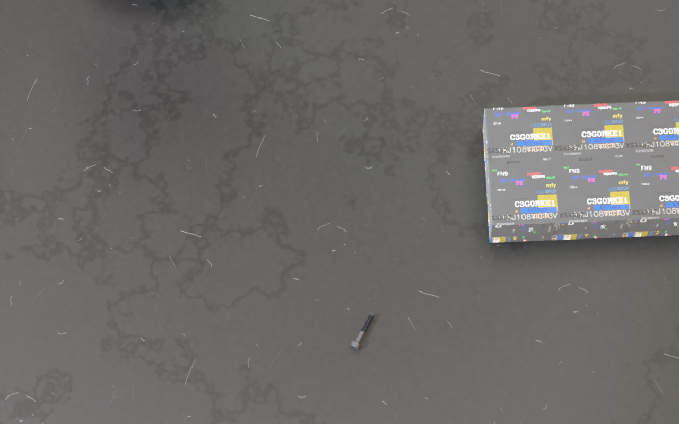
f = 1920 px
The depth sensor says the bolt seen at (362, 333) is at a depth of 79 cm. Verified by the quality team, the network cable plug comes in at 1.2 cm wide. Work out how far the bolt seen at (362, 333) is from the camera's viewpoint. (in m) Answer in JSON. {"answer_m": 0.79}
